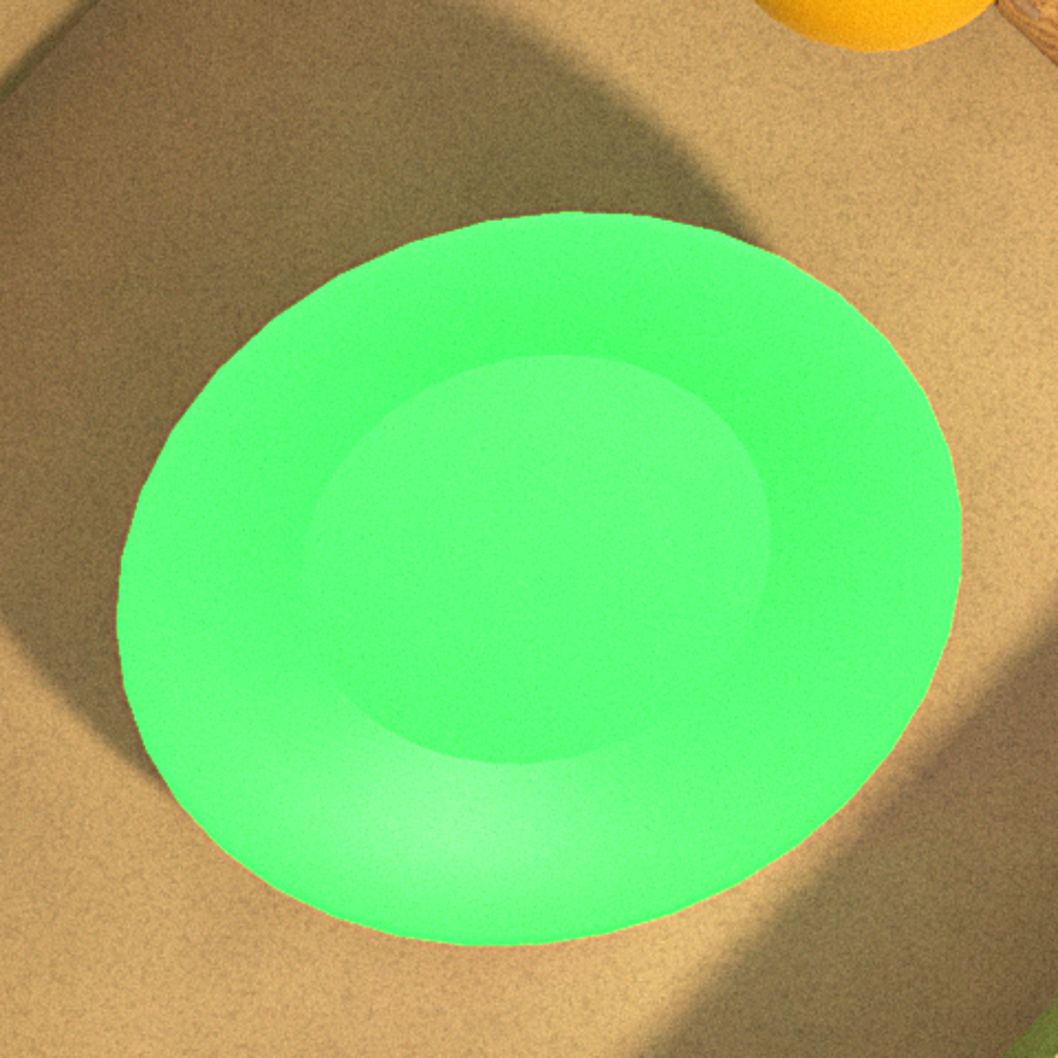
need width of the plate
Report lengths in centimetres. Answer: 16.7
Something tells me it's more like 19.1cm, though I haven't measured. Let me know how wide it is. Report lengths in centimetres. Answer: 16.7
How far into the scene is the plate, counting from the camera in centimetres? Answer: 78.2
